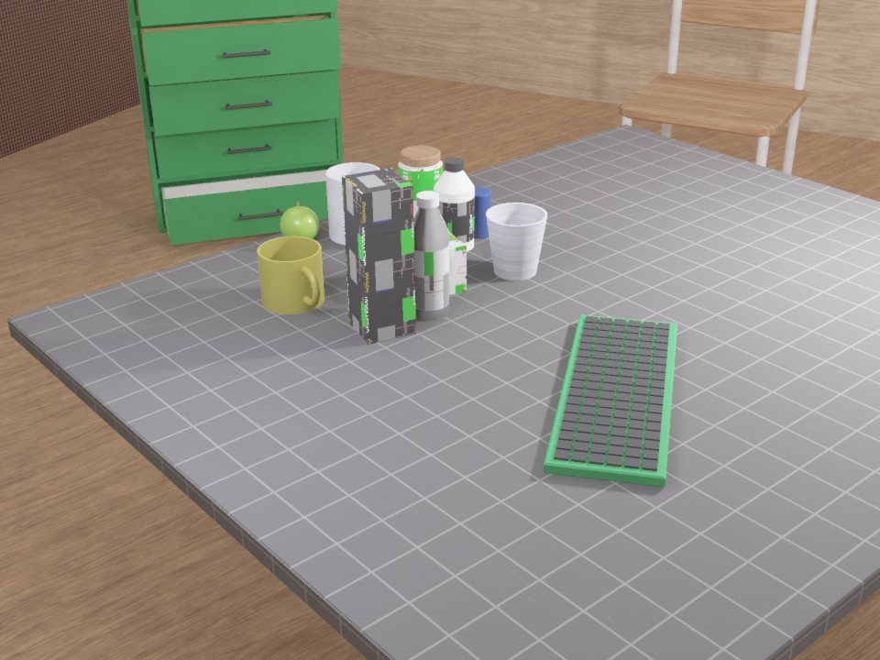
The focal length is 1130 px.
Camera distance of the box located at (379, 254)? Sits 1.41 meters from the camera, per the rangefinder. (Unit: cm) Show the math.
Distance from the camera = 141.0 cm (your figure)
No estimate is needed, so the answer is 141.0 cm.
